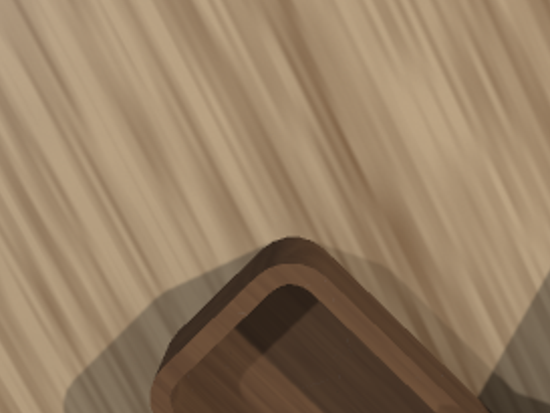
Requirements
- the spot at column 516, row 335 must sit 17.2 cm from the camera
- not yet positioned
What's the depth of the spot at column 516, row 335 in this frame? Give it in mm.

269

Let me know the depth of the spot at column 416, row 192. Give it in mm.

262

